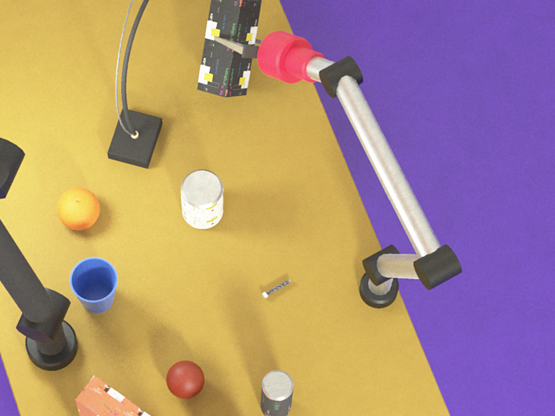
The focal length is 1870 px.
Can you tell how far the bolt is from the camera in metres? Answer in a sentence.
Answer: Relative to the camera, the bolt sits at a depth of 3.32 m.
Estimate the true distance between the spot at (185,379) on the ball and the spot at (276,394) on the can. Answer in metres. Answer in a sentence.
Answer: Taking depth into account, the spot at (185,379) on the ball and the spot at (276,394) on the can are 0.17 m apart.
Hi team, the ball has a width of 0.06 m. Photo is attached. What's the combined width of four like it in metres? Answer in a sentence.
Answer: Going by the figure you gave, it's 0.24 m.
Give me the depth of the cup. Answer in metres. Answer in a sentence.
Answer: Along the camera's viewing axis, the cup is 3.11 m out.
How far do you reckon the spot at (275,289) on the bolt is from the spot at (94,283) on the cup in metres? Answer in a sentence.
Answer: The Euclidean distance from the spot at (275,289) on the bolt to the spot at (94,283) on the cup measures 0.3 m.
